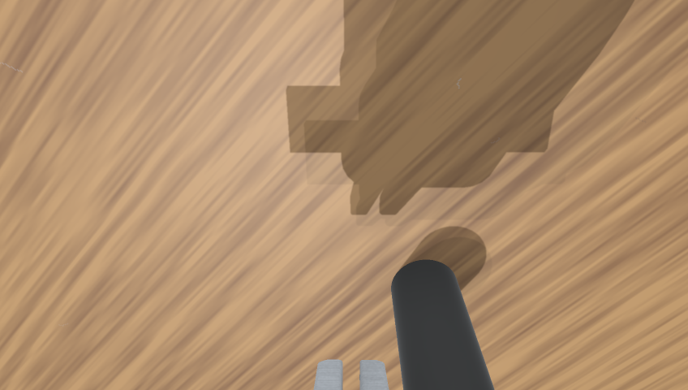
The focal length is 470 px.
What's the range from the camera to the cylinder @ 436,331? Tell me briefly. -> Roughly 0.16m from the viewpoint.
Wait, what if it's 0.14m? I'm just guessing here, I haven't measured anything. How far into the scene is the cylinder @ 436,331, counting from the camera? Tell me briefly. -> Close to 0.16m.
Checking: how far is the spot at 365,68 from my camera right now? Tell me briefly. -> Approximately 0.166m.
